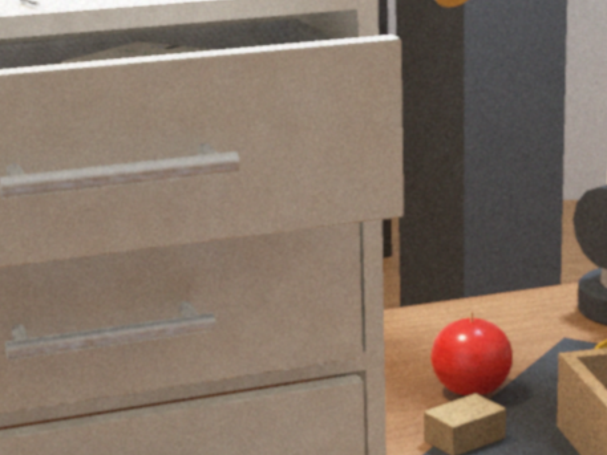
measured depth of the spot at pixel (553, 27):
2556 millimetres
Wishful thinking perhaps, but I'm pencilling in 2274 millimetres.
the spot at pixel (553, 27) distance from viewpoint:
2556 millimetres
